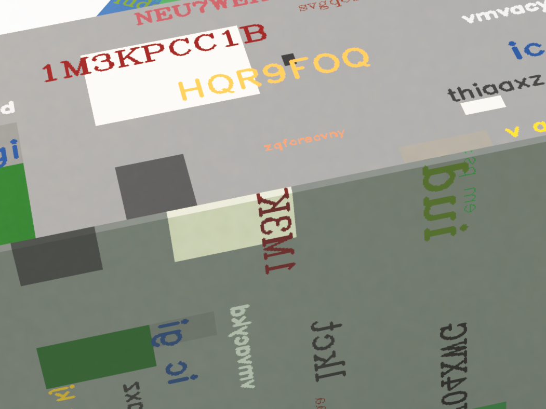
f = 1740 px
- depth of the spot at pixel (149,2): 58.5 cm
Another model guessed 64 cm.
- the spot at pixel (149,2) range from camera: 58.5 cm
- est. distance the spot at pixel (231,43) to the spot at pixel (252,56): 0.6 cm
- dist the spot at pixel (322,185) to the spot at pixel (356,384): 5.2 cm
